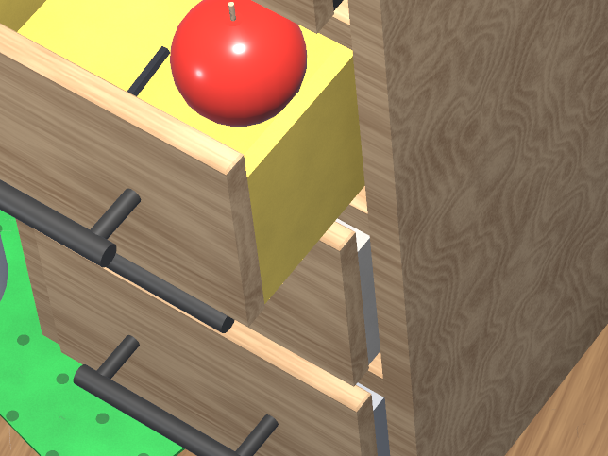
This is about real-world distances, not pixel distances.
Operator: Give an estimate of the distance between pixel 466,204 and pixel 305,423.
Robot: 0.6 ft
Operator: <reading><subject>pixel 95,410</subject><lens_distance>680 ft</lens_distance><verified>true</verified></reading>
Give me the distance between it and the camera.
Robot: That 680 ft doesn't fit this picture. I'd estimate 5.9 ft.
